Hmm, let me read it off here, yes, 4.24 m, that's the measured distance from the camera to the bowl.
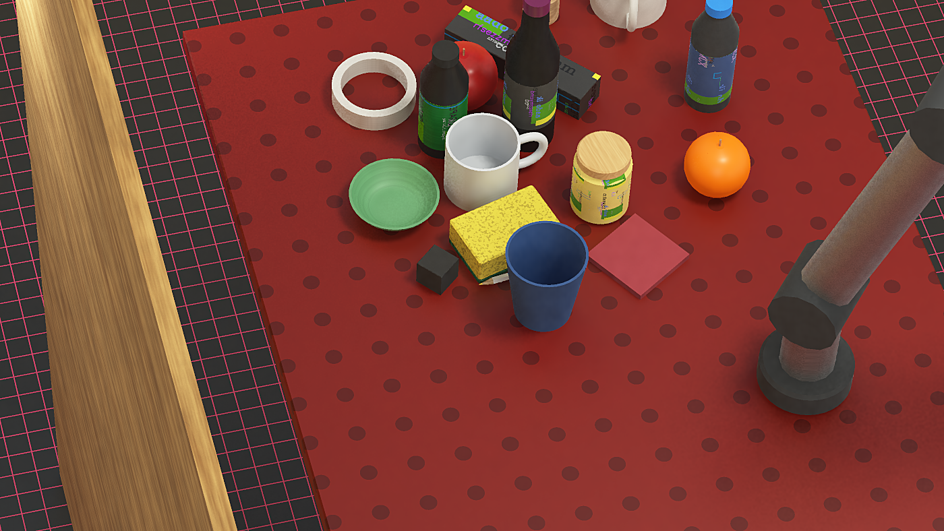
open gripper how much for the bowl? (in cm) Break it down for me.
Distance from the camera ≈ 424.0 cm, as given
Edges: (348, 194), (439, 194)
Size in the image = 439 - 348 = 91 px
Focal length ≈ 3770 px
Real size = distance from the camera × size in the image / focal length = 424.0 × 91 / 3770 = 10.2 cm
